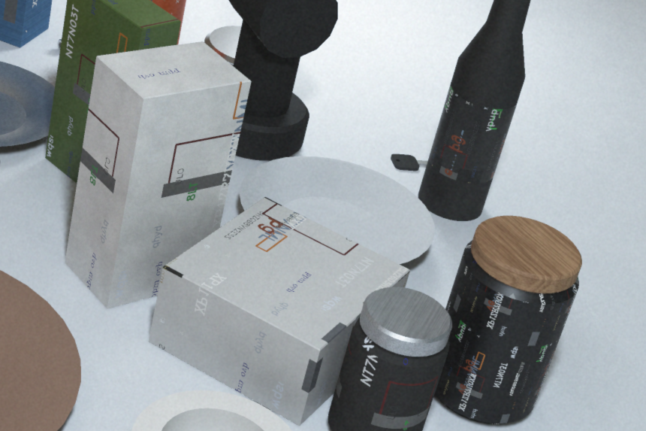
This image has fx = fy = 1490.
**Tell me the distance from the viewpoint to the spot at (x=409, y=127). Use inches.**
57.1 inches.

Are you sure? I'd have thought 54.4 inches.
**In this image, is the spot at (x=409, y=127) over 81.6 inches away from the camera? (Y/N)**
N.

